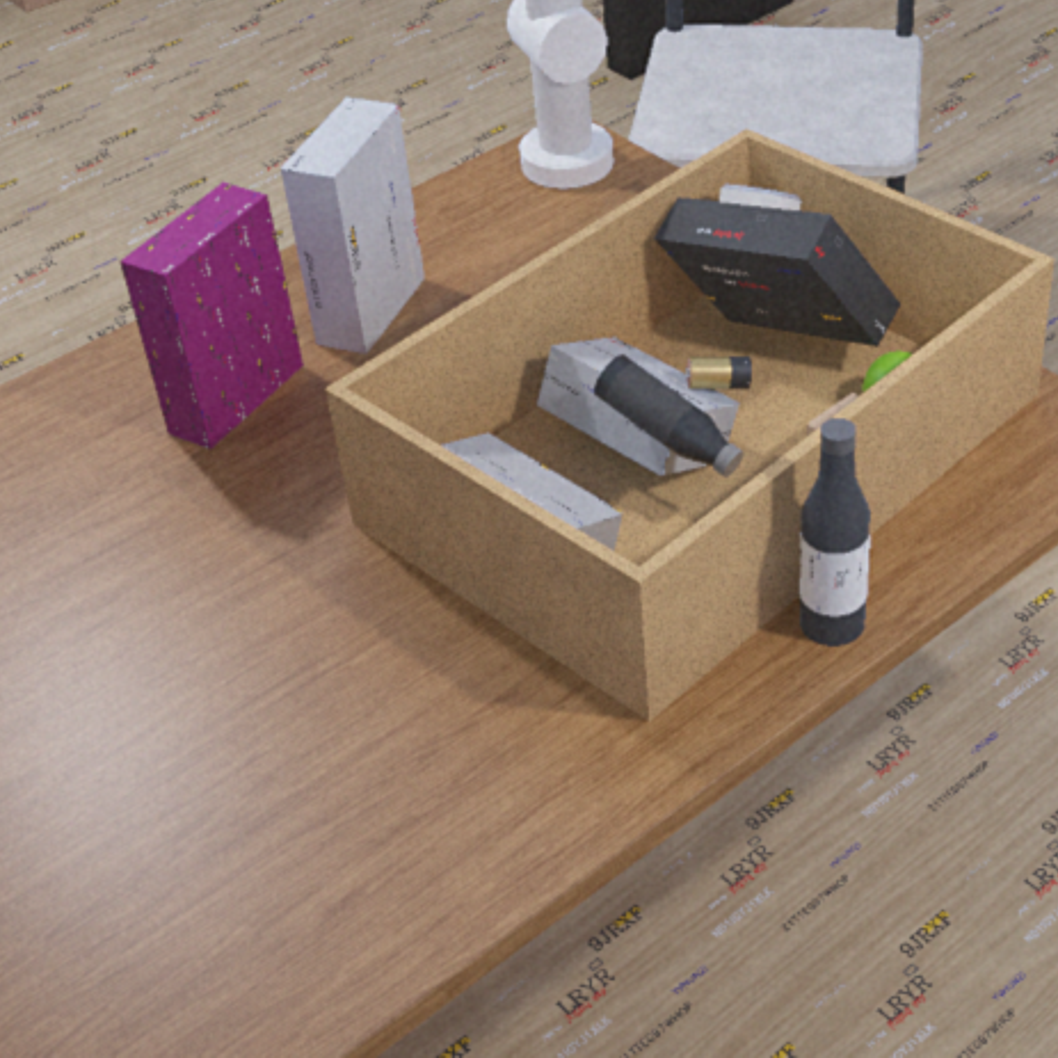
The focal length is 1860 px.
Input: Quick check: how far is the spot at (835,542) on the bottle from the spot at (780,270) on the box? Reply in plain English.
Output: The distance is about 0.38m.
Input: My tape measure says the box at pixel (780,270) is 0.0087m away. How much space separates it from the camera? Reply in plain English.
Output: I think there's been a mix-up: it looks like 1.87m, not 0.0087m.
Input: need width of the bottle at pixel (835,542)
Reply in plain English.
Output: That'd be about 0.06m.
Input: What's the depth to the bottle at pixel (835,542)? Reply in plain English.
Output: It's 1.6m away.
